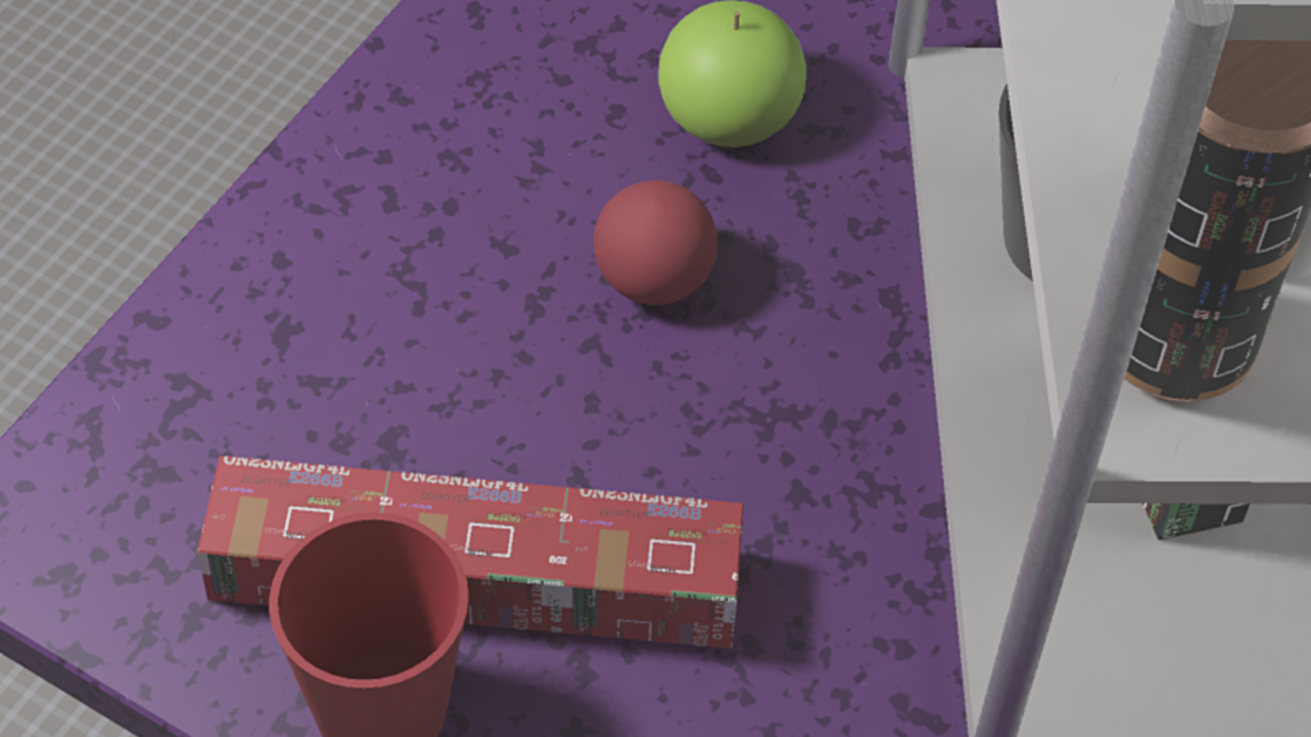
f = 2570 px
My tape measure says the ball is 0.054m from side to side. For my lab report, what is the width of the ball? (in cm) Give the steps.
True size ≈ 5.4 cm (your figure)
No estimate is needed, so the answer is 5.4 cm.
